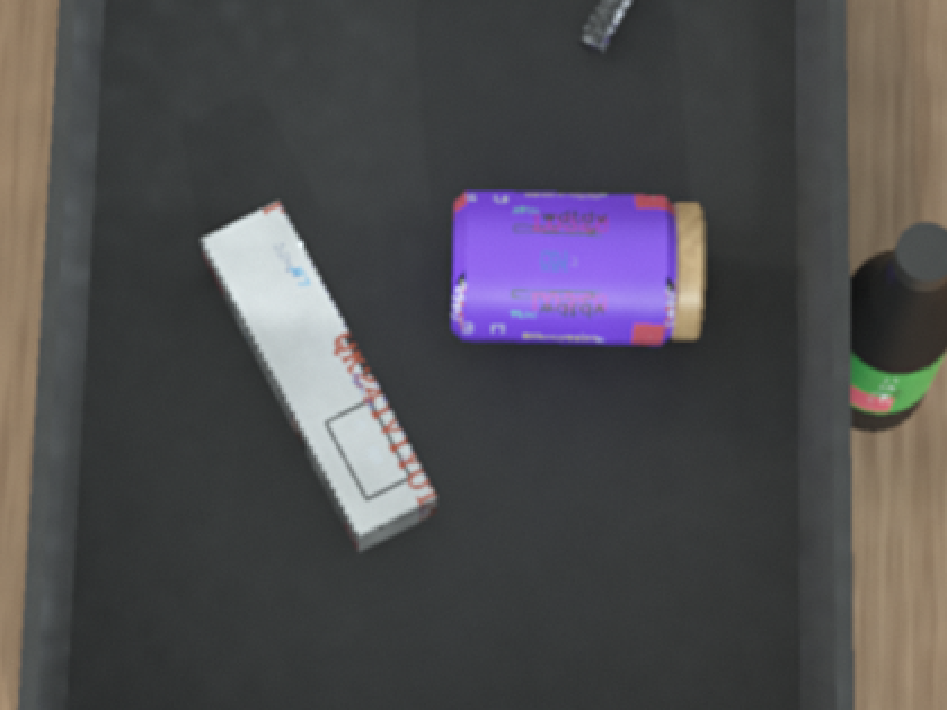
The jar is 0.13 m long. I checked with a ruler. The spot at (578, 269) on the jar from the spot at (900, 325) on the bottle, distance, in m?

0.19 m

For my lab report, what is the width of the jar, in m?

0.08 m

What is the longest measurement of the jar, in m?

0.13 m

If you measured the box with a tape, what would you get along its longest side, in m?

0.19 m

